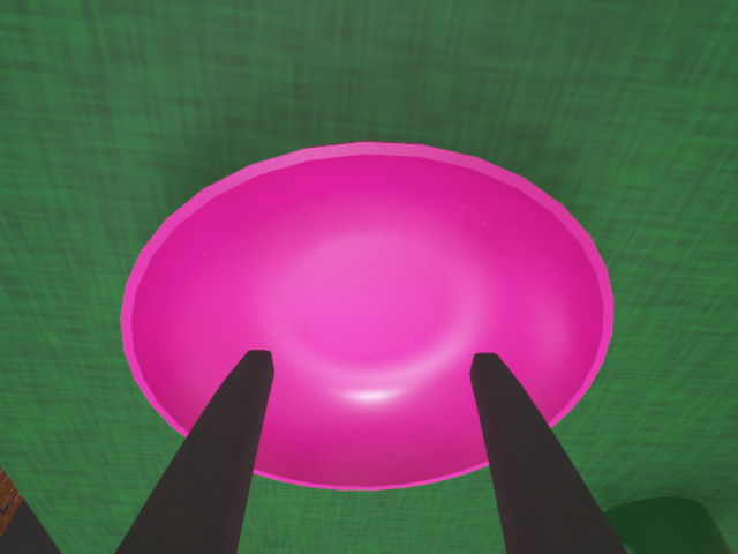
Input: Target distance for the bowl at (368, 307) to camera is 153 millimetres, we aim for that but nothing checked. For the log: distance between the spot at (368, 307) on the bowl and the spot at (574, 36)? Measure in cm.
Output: 11.5
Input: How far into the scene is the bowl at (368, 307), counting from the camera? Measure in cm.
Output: 18.6
